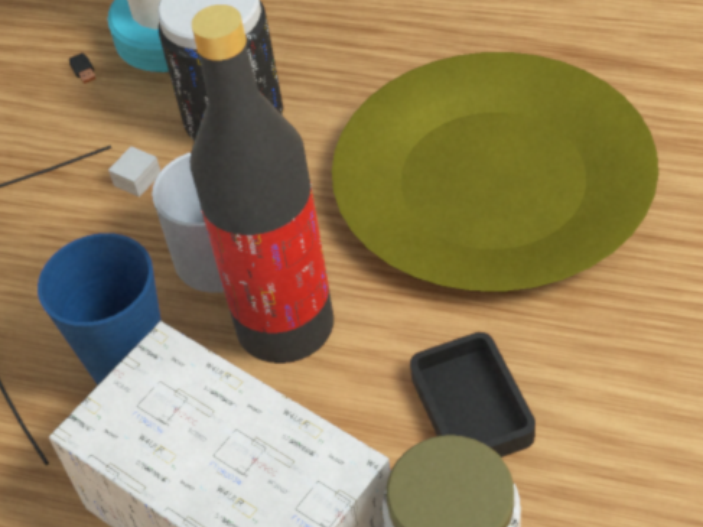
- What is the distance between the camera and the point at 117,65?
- 46.8 in.
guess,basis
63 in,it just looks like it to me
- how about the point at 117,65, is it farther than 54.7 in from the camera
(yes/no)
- No.
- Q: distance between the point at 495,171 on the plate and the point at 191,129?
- 10.2 in.
